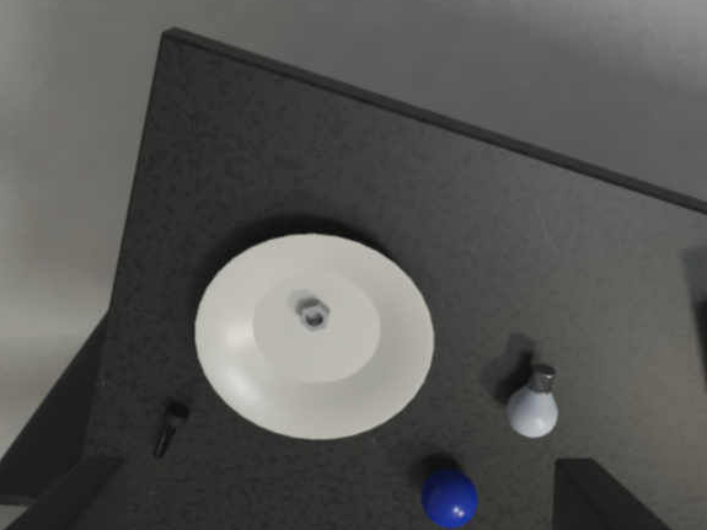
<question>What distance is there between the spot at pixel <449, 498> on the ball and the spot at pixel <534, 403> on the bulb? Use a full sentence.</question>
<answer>As the crow flies, the spot at pixel <449, 498> on the ball to the spot at pixel <534, 403> on the bulb is 8.4 cm.</answer>
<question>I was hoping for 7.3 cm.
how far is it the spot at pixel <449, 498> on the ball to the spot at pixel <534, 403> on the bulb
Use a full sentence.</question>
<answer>Measured in 3D, the distance from the spot at pixel <449, 498> on the ball to the spot at pixel <534, 403> on the bulb is 8.4 cm.</answer>
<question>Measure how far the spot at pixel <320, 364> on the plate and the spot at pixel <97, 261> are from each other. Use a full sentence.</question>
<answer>Measured in 3D, the distance from the spot at pixel <320, 364> on the plate to the spot at pixel <97, 261> is 110.8 cm.</answer>
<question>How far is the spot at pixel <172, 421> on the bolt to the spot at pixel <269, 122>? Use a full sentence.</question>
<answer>In the real scene, the spot at pixel <172, 421> on the bolt and the spot at pixel <269, 122> are separated by 20.2 cm, point to point.</answer>
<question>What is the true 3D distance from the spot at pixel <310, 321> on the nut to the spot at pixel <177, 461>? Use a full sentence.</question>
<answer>The spot at pixel <310, 321> on the nut and the spot at pixel <177, 461> are 15.1 cm apart.</answer>
